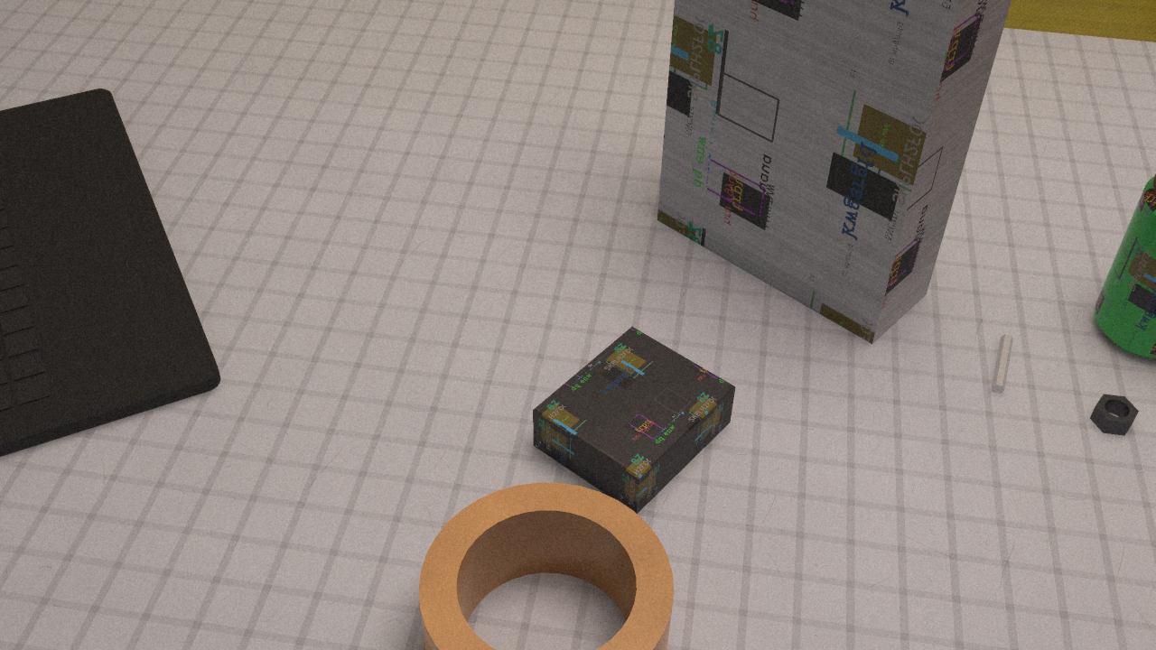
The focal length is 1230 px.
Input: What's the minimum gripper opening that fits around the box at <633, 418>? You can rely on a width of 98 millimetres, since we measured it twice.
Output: 98 millimetres
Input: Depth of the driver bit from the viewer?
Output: 785 millimetres
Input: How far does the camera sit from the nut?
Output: 761 millimetres
